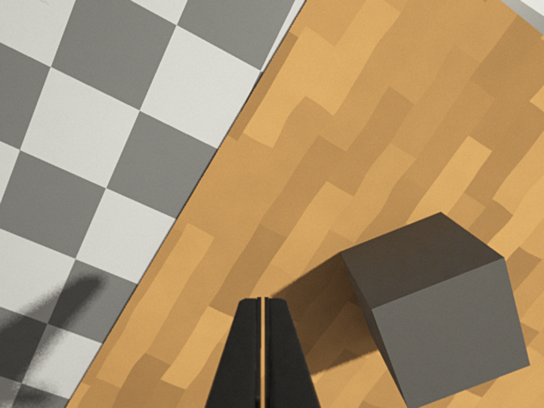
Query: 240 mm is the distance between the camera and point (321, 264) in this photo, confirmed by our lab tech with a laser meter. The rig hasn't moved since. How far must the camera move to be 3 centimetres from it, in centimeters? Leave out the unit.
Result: 21
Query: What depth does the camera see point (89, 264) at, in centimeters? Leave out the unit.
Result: 23.1
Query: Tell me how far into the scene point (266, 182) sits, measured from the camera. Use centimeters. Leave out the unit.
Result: 22.3
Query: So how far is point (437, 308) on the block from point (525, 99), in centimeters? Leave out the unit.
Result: 11.8
